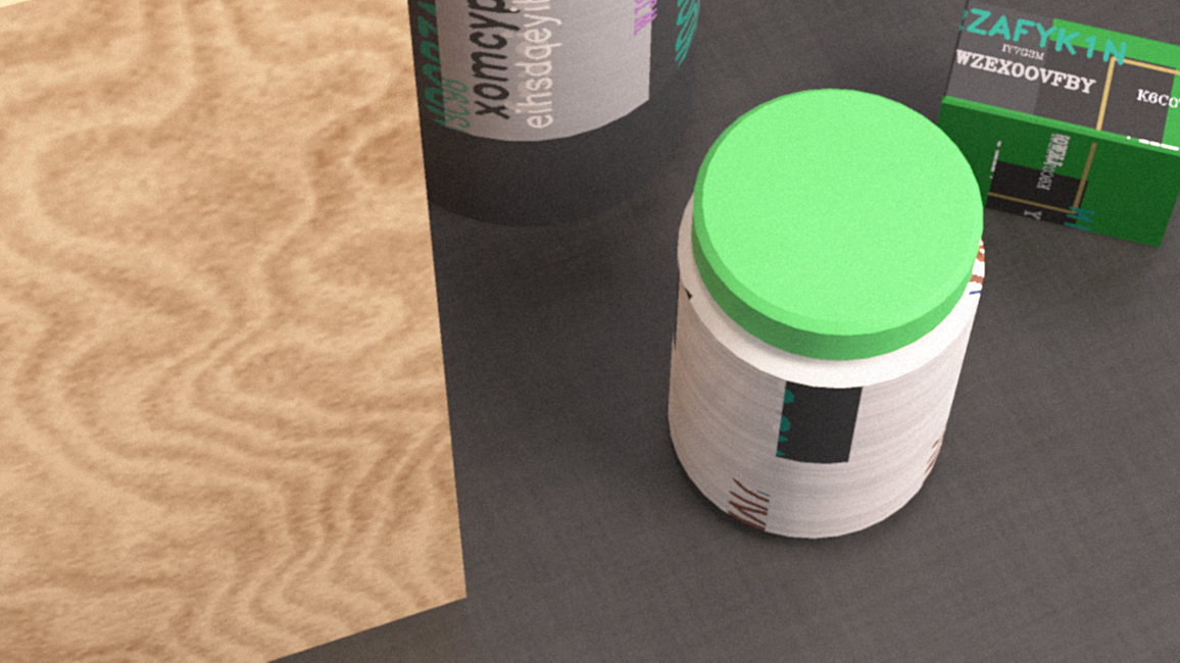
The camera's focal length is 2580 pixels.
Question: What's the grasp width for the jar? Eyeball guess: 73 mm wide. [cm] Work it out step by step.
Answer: Distance from the camera ≈ 56.1 cm
Endpoints: (675, 304), (971, 322)
Apparent size = √((971 − 675)² + (322 − 304)²) = 297 px
Actual size = distance from the camera × apparent size ÷ focal length = 56.1 × 297 ÷ 2580 = 6.5 cm
